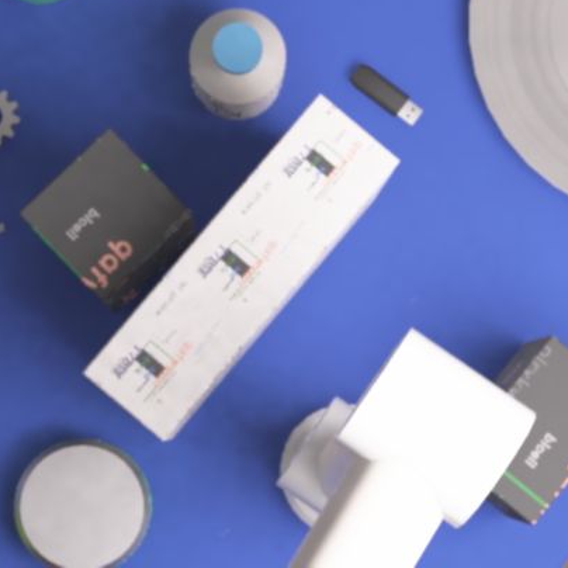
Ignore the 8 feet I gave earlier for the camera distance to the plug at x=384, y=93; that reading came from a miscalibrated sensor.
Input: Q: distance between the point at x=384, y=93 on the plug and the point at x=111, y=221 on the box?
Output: About 1 foot.
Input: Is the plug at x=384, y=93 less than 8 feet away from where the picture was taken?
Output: Yep.
